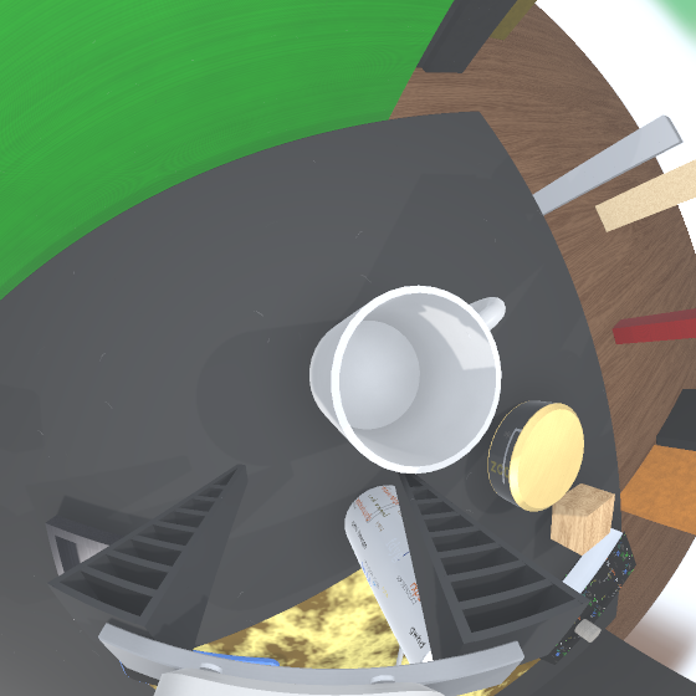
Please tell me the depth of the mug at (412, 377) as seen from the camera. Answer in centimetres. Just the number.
20.6

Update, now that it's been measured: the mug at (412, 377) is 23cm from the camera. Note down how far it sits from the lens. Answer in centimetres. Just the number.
23

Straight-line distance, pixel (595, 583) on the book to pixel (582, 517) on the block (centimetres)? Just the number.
15.4

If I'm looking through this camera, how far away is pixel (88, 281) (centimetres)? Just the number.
18.6

